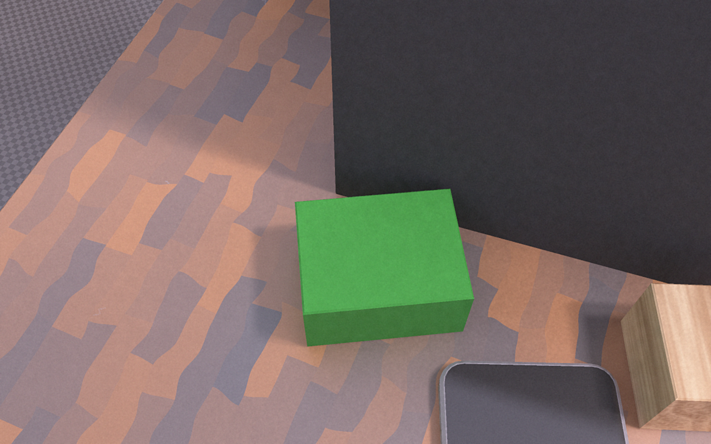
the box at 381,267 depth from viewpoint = 11.4 inches
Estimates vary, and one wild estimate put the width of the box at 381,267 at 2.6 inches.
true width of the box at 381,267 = 2.7 inches
